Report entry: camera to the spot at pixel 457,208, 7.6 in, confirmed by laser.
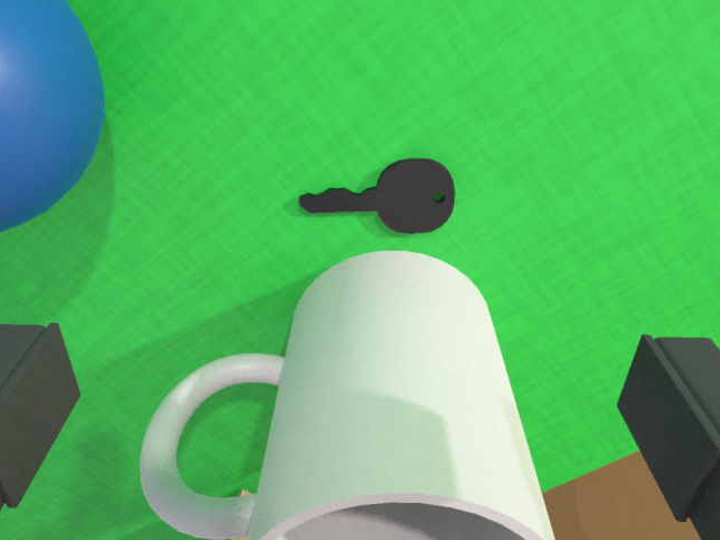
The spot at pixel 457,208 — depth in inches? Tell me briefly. The spot at pixel 457,208 is at a depth of 7.6 in.
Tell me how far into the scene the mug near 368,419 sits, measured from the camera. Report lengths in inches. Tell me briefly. The distance from the camera to the mug near 368,419 is 5.3 in.
